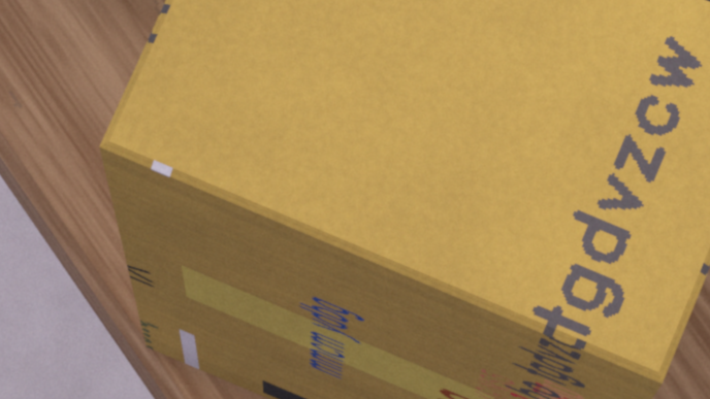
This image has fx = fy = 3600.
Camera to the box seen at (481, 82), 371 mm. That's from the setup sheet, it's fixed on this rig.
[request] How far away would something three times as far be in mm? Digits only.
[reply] 1113
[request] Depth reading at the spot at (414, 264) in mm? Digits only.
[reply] 367
